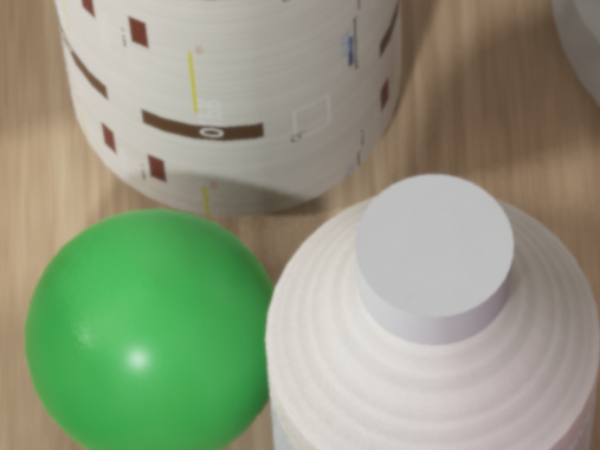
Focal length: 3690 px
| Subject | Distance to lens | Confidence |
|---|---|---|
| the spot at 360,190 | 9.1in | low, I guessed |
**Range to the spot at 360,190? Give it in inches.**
It's roughly 33.7in from the lens.

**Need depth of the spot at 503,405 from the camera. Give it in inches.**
Roughly 28.1in.

